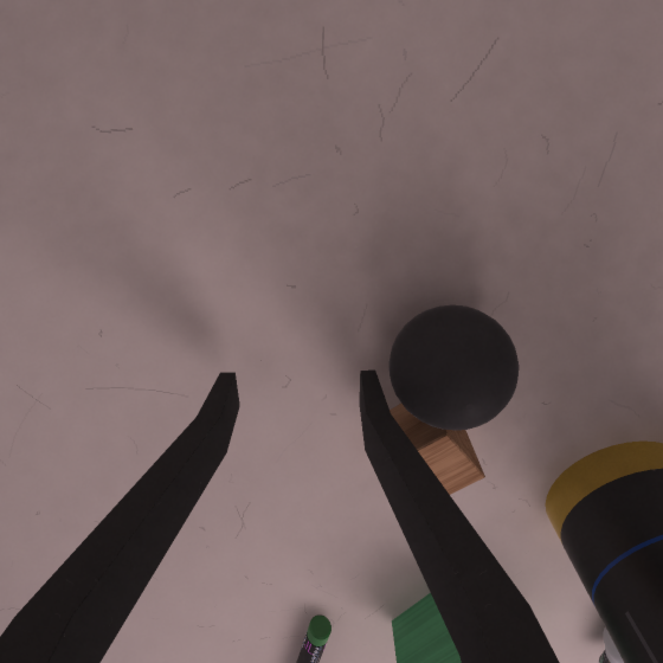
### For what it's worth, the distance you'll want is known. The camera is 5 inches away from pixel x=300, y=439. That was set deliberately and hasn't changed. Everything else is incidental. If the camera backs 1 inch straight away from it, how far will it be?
6 inches

